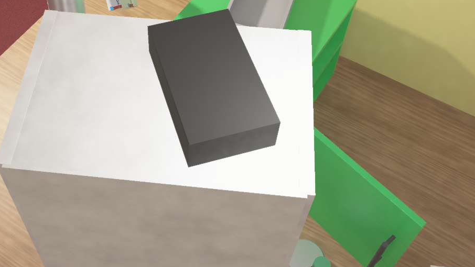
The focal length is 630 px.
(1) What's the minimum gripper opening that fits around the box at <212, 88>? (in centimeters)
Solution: 9.8
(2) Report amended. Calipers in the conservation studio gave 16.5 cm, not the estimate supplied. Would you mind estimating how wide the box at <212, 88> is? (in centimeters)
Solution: 16.5
